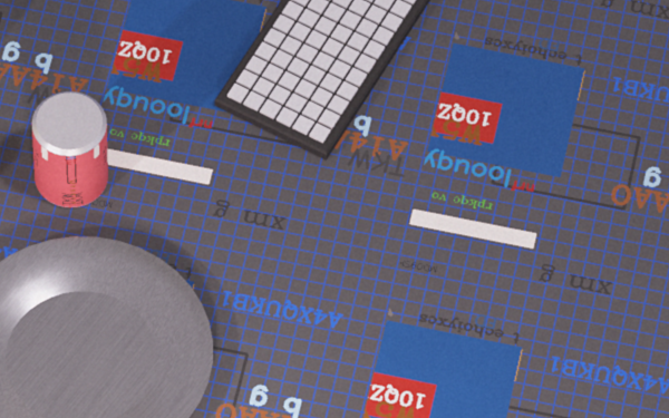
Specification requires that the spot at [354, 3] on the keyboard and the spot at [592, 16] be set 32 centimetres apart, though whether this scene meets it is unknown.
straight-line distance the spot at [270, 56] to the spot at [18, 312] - 39 centimetres
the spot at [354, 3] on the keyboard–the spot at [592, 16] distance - 25 centimetres
